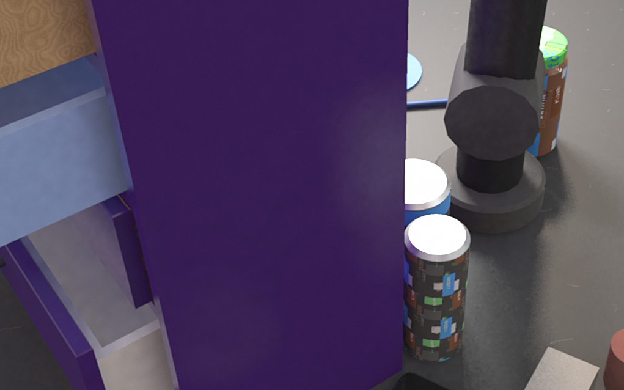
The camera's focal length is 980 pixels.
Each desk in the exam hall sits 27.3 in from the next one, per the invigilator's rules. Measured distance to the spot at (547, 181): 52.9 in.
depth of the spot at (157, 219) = 30.3 in
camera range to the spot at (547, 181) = 52.9 in
